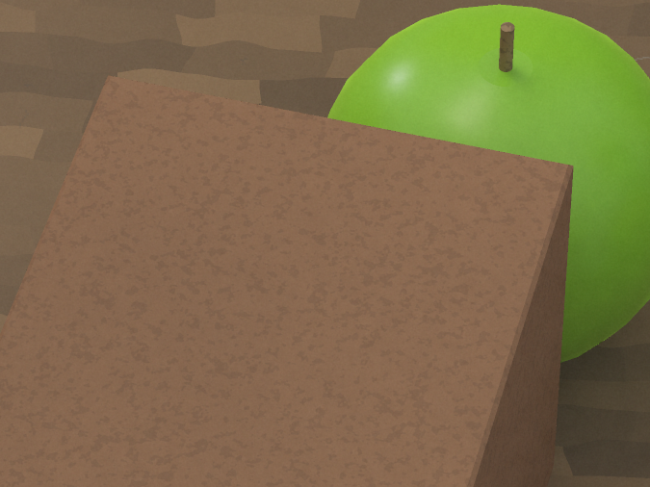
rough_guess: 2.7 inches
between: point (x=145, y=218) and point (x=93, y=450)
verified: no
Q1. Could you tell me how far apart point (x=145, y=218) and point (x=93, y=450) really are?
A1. 2 inches

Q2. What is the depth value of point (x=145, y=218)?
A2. 30.2 inches

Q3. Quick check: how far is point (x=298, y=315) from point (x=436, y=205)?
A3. 1.3 inches

